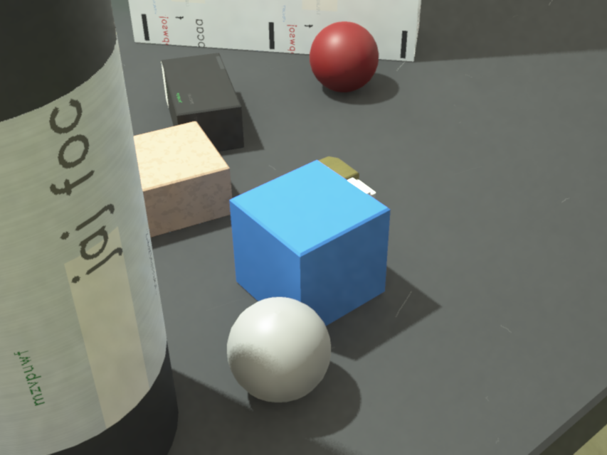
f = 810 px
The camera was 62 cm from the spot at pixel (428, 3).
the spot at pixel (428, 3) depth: 62 cm
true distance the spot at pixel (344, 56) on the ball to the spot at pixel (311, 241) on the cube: 19.6 cm
